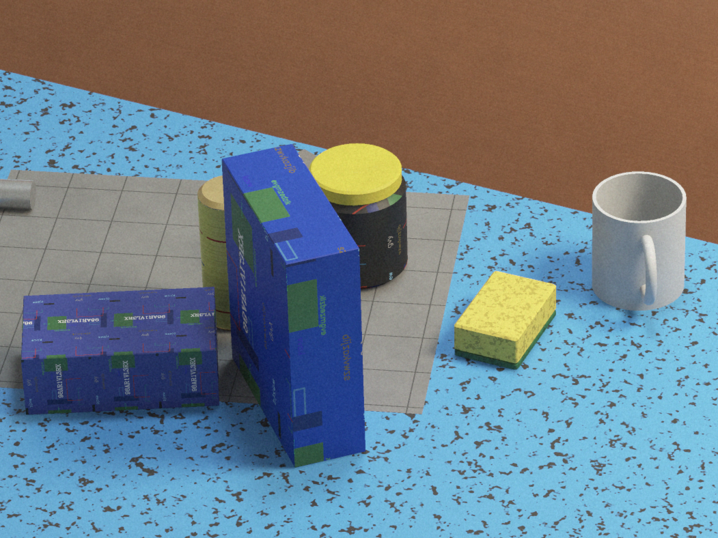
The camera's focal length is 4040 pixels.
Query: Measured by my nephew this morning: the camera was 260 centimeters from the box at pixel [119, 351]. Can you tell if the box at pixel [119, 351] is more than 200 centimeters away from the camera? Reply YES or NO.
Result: YES
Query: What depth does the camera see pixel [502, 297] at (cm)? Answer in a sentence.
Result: Pixel [502, 297] sits 267 centimeters from the camera.
